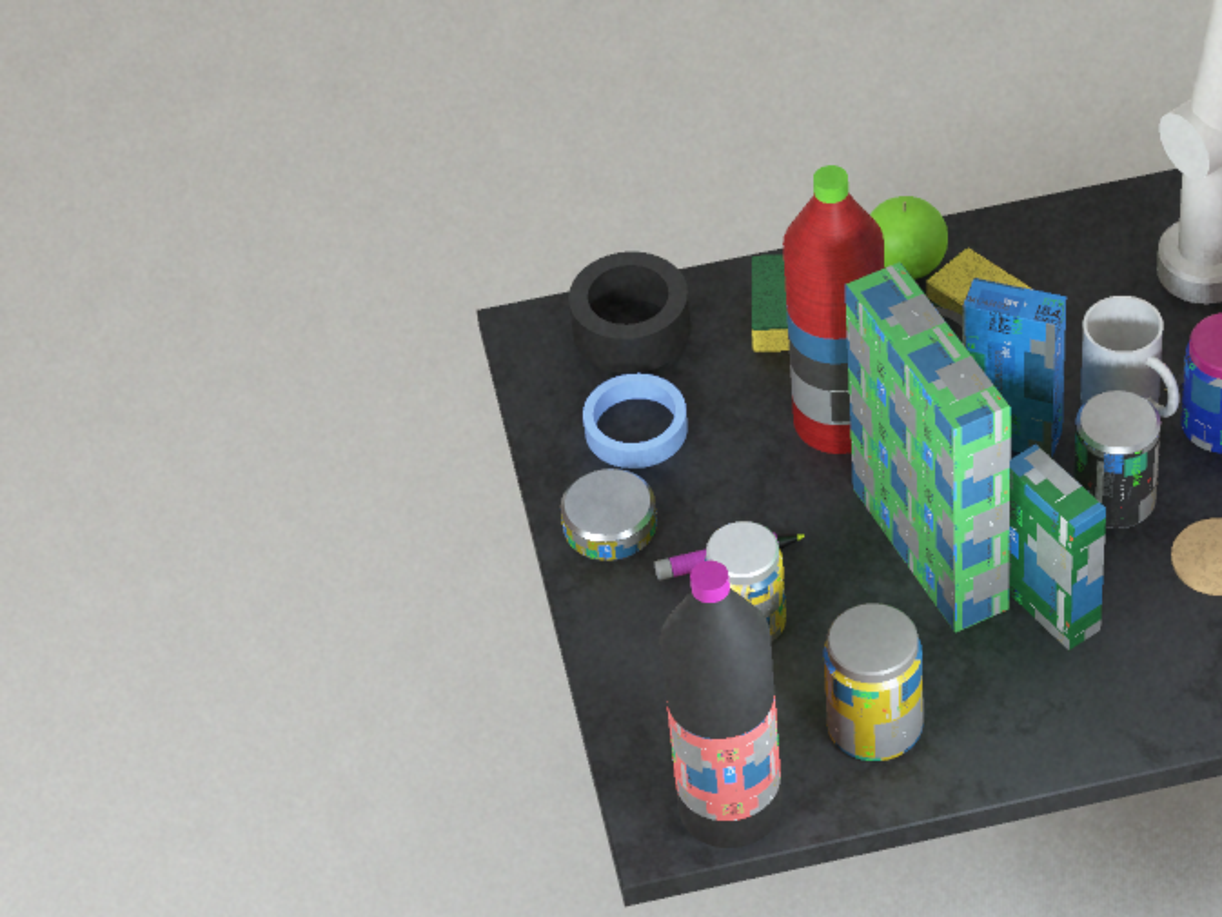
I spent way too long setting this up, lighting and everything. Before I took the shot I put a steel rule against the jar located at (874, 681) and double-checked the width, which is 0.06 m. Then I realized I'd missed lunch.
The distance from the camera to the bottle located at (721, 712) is 2.14 m.
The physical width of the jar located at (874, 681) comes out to 0.06 m.
